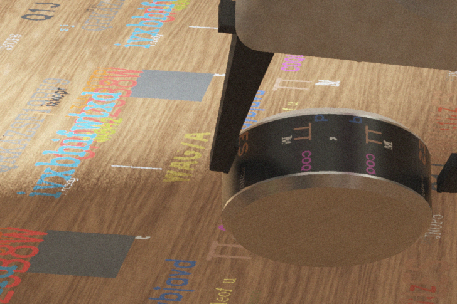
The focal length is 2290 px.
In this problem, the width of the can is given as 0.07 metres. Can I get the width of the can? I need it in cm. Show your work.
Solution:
Actual size = 7.0 cm (given)
So the width is 7.0 cm.
